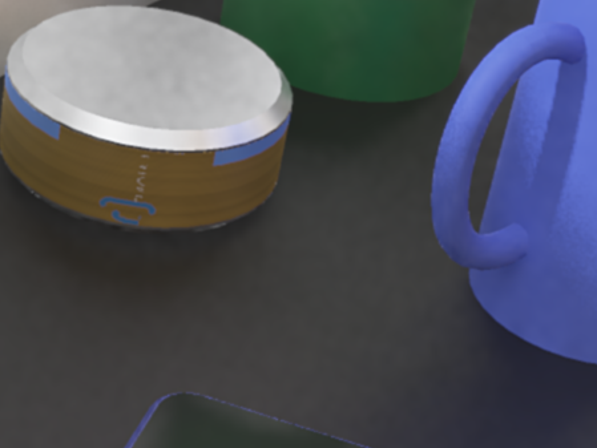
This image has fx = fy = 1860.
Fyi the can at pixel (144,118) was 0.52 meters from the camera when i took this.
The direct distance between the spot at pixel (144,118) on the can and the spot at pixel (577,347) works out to 0.14 meters.
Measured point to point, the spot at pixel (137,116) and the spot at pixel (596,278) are 0.13 meters apart.
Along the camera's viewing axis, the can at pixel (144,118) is 0.52 meters out.
